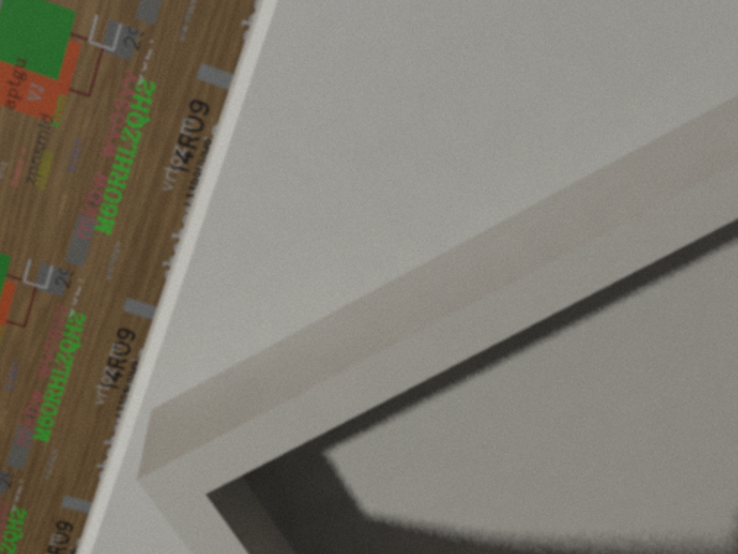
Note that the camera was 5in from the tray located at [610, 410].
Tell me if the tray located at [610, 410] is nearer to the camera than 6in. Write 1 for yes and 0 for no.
1
